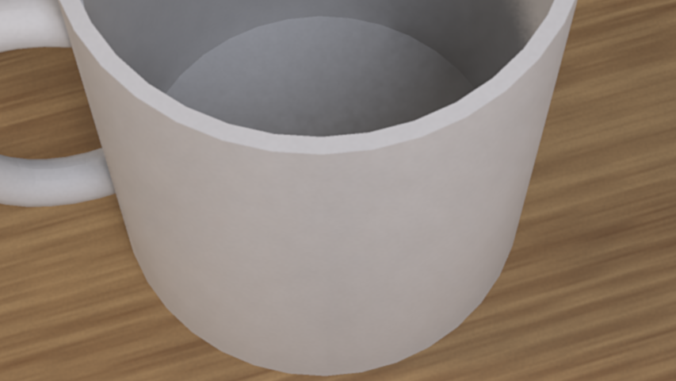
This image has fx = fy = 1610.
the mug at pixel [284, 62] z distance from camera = 37.7 cm
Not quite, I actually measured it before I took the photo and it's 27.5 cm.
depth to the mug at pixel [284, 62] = 27.5 cm
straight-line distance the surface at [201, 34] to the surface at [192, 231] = 6.4 cm
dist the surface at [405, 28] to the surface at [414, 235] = 7.4 cm
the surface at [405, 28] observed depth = 27.6 cm
